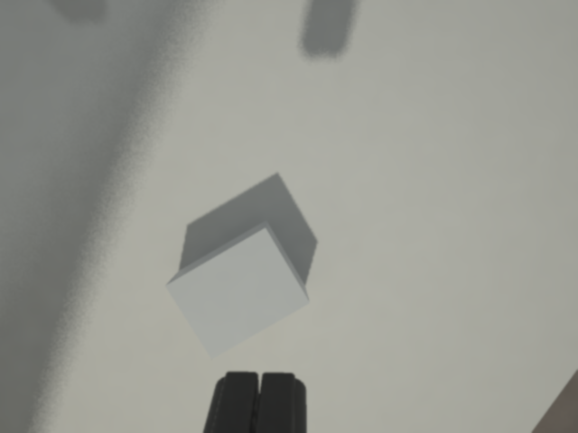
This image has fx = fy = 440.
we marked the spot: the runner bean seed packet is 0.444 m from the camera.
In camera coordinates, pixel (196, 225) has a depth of 0.25 m.
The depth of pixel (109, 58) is 0.238 m.
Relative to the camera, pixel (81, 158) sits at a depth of 0.244 m.
